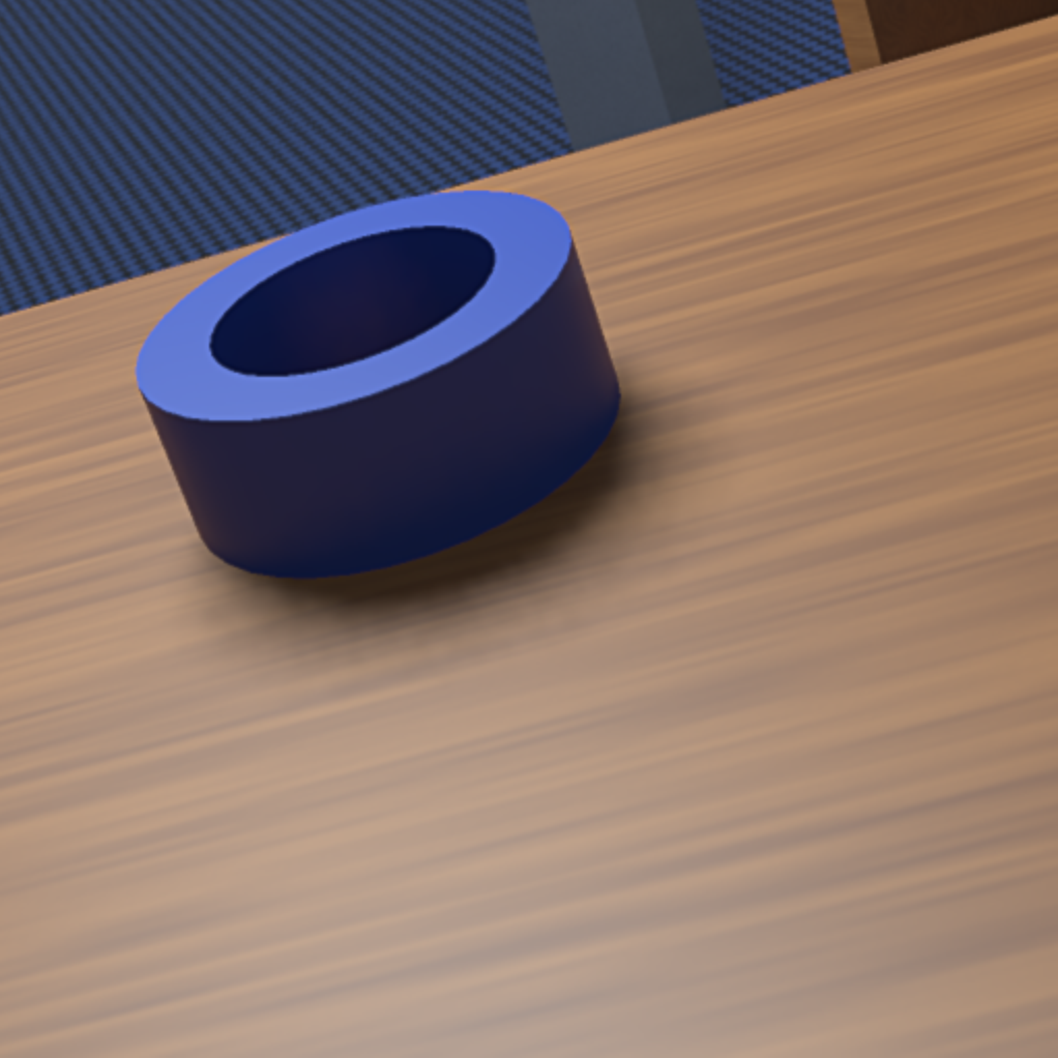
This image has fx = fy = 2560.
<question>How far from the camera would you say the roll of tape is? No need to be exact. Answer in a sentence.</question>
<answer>It's about 0.25 m away.</answer>
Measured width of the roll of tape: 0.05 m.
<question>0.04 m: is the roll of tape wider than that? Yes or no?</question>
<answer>Yes.</answer>
